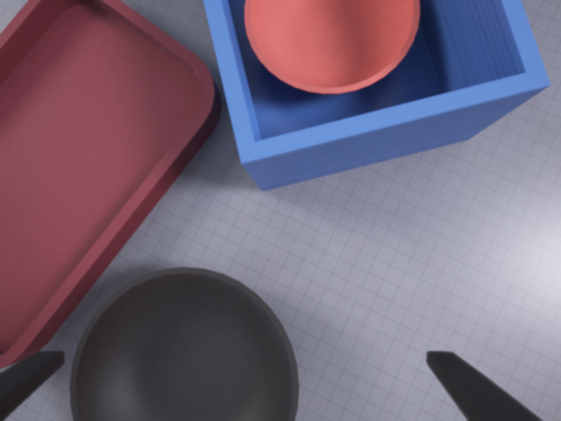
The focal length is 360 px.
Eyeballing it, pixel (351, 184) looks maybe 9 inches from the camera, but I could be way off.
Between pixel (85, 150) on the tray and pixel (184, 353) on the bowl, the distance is 5 inches.
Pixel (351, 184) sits 7.9 inches from the camera.
